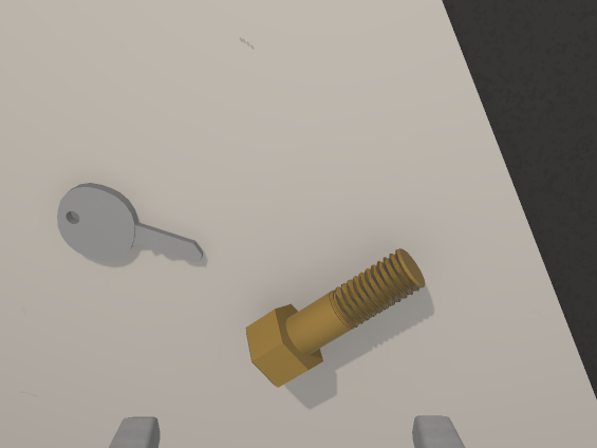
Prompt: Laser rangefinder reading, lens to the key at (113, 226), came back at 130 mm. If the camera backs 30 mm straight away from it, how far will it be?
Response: 160 mm

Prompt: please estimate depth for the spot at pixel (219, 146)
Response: about 122 mm

